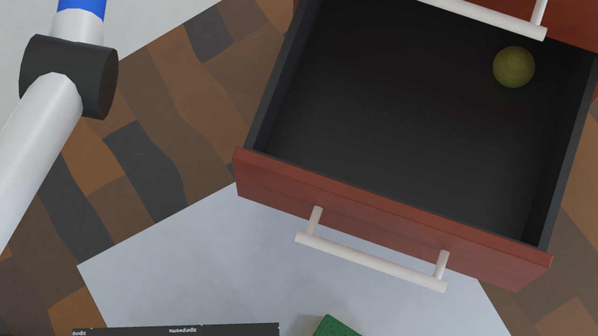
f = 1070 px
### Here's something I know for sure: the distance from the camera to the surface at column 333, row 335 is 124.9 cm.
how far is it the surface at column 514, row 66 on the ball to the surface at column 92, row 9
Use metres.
0.45m

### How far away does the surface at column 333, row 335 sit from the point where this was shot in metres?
1.249m

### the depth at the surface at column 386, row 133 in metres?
1.028m

